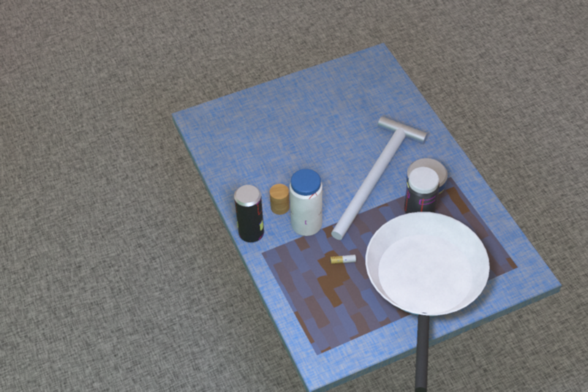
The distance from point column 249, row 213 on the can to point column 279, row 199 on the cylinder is 0.1 m.
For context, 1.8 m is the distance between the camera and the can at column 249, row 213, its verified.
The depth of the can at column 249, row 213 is 1.8 m.
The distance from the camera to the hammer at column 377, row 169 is 2 m.
